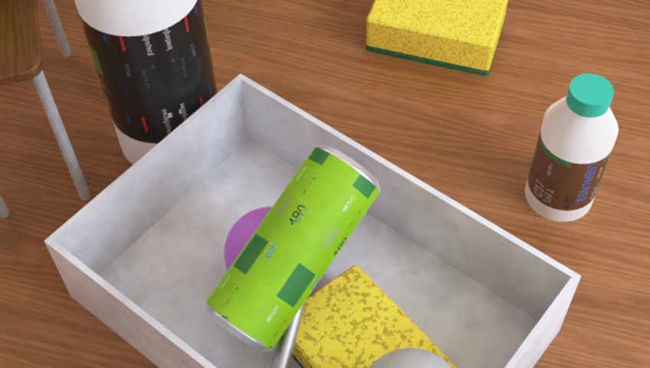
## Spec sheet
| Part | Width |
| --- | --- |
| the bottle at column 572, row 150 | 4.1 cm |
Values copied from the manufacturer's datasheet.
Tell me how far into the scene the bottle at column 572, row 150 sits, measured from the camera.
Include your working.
True span = 4.1 cm (given)
Edge pixels: (539, 135), (608, 158)
Span in pixels = √((608 − 539)² + (158 − 135)²) = 73 px
Focal length ≈ 890 px
Distance from the camera = focal length × true span ÷ span in pixels = 890 × 4.1 ÷ 73 = 50.0 cm
